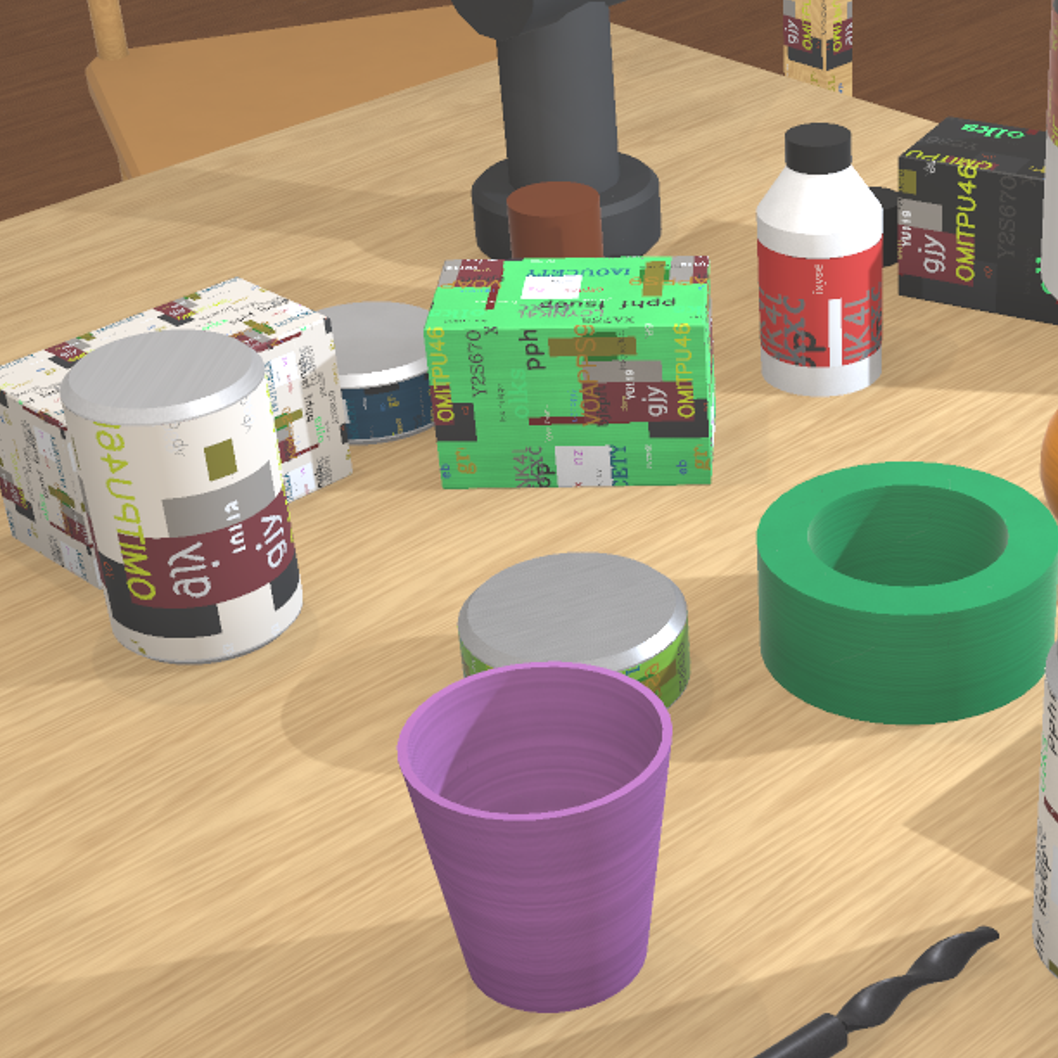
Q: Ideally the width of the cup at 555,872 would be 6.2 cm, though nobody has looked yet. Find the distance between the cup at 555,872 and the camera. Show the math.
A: True size ~ 7.2 cm
Endpoints: (437, 871), (665, 795)
Size in pixels = sqrt((665 - 437)**2 + (871 - 795)**2) = 240 px
Focal length ~ 2280 px
Depth = focal length * true size / size in pixels = 2280 * 7.2 / 240 = 68.4 cm
